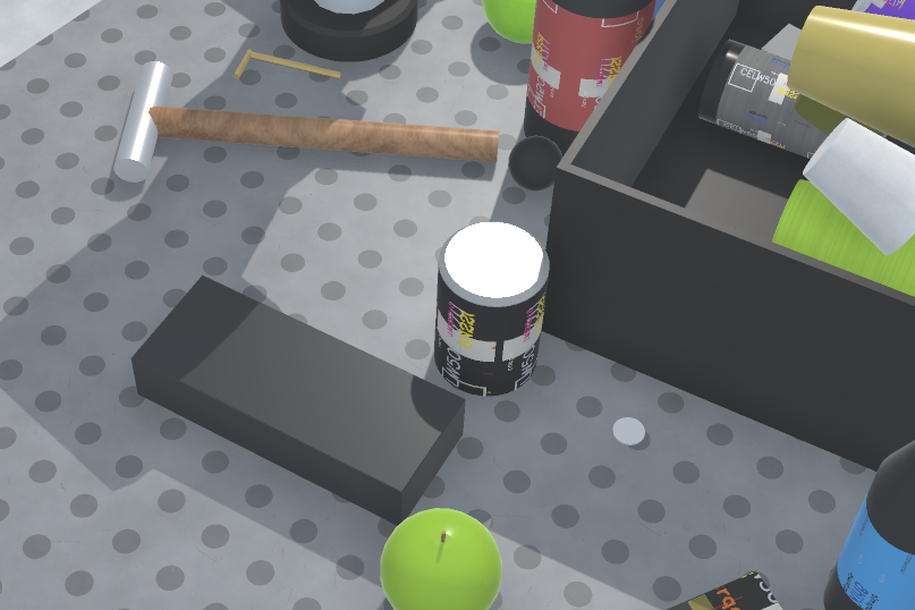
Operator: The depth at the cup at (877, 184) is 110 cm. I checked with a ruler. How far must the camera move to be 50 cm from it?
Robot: 60 cm
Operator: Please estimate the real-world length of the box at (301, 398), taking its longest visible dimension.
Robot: 22.6 cm
